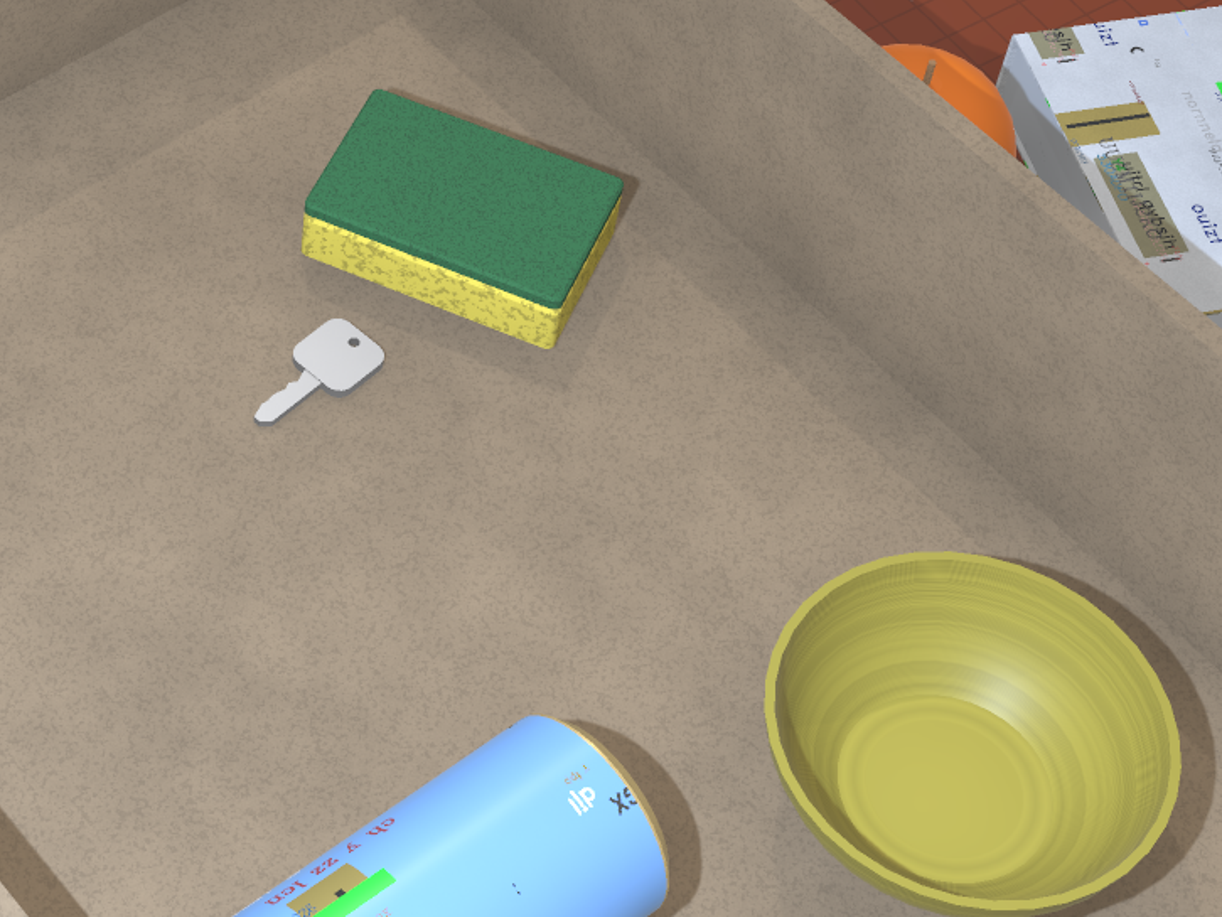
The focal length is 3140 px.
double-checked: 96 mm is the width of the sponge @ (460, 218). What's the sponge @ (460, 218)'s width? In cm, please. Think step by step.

Actual span = 9.6 cm, as given
No estimate is needed, so the answer is 9.6 cm.
